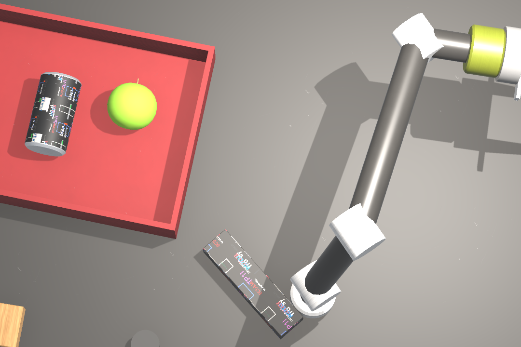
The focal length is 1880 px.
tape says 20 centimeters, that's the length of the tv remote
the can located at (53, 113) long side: 13 centimeters.
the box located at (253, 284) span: 18 centimeters.
